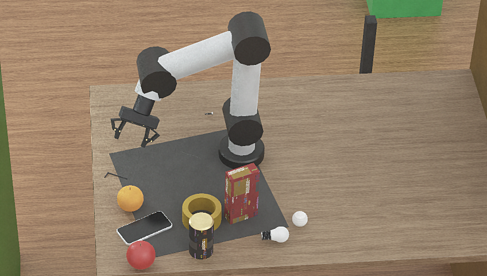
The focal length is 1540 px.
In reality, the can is 0.06 meters wide.
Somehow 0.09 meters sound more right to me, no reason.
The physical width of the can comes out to 0.06 meters.
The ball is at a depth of 4.22 meters.
